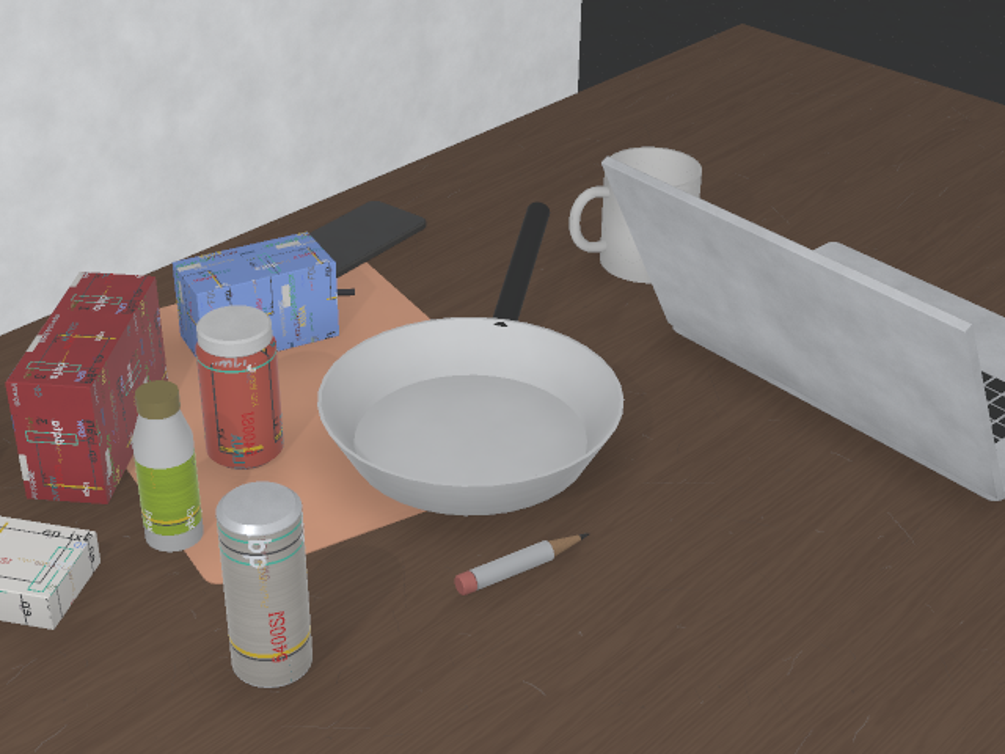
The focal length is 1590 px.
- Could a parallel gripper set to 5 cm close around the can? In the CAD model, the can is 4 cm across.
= Yep.
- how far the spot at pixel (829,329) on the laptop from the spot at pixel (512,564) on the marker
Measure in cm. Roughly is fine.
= 24
